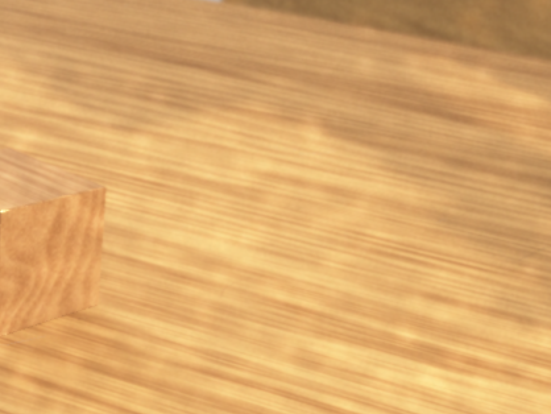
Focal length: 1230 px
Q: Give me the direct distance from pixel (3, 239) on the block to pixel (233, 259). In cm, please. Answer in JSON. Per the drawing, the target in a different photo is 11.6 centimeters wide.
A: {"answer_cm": 8.4}
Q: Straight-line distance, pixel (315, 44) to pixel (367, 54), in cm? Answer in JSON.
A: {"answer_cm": 2.9}
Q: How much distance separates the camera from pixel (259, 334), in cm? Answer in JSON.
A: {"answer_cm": 29.2}
